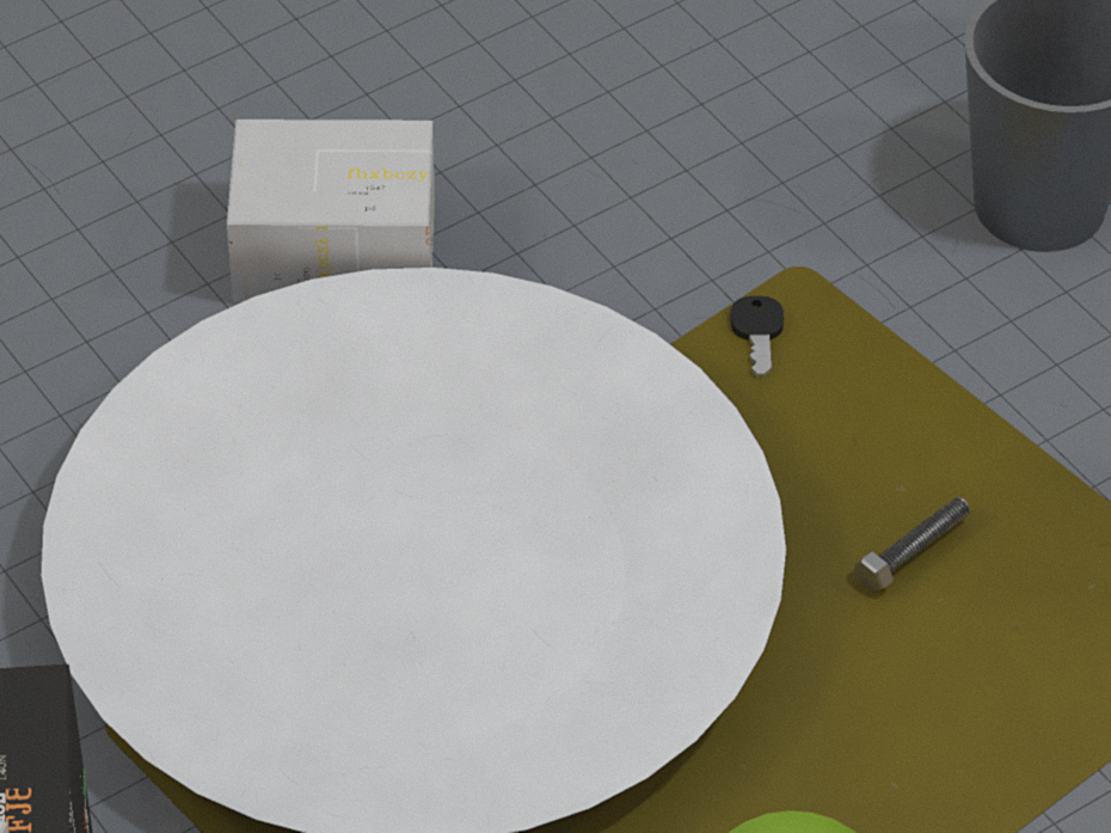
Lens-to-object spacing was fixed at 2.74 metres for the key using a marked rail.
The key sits 2.74 metres from the camera.
